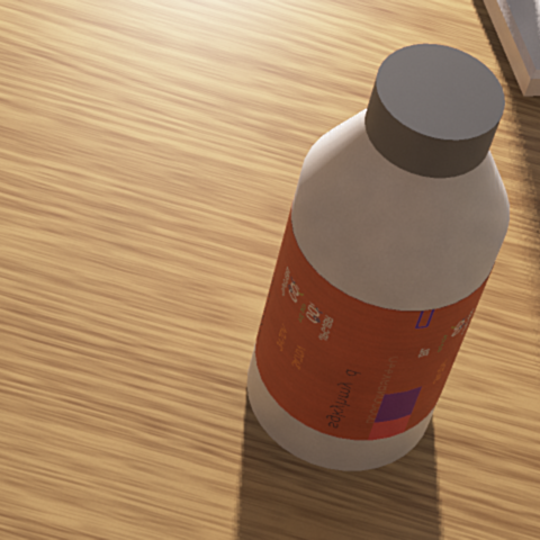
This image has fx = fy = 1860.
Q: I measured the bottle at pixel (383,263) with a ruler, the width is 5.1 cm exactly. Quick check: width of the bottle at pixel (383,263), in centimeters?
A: 5.1 cm
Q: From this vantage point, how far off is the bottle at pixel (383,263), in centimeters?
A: Roughly 43.5 cm
